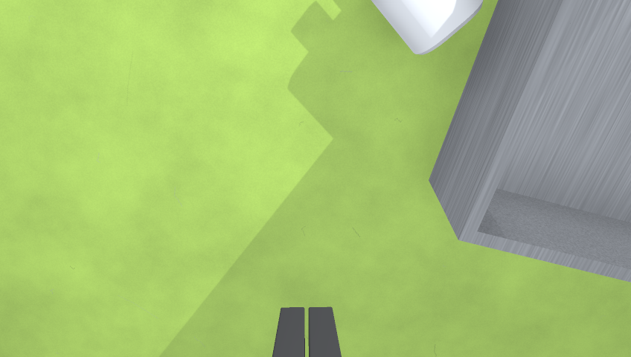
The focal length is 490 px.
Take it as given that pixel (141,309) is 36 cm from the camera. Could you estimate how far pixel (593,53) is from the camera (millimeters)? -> 280
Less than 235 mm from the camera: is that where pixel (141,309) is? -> no
